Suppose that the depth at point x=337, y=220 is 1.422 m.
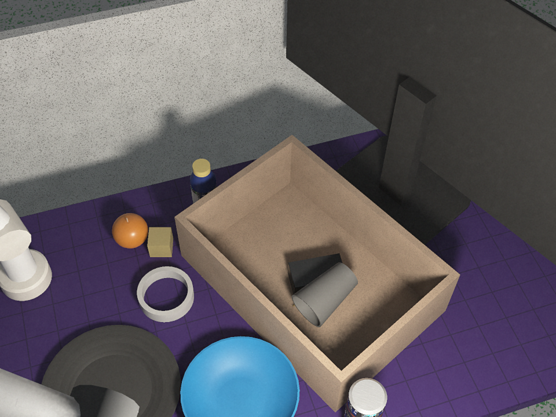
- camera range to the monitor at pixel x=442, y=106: 1.231 m
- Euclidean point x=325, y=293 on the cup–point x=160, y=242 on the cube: 0.316 m
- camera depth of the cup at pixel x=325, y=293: 1.247 m
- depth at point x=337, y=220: 1.422 m
